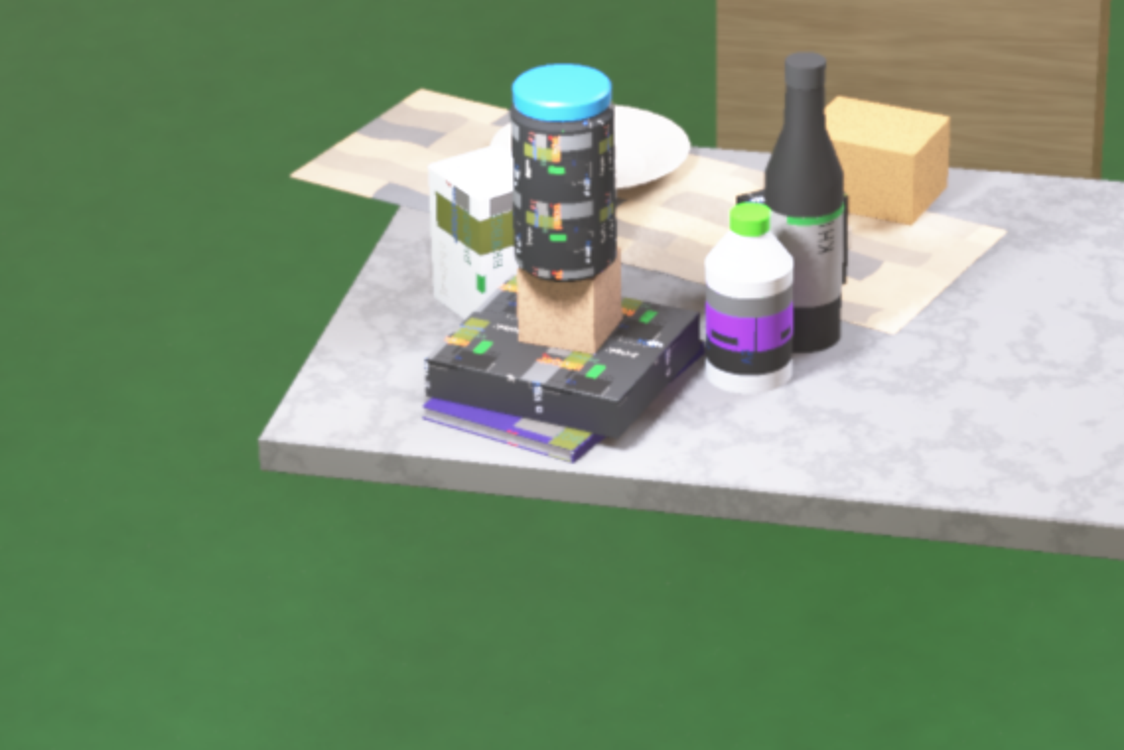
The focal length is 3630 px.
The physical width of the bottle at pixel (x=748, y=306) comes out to 0.06 m.
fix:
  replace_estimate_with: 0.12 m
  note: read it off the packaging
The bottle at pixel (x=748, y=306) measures 0.12 m across.
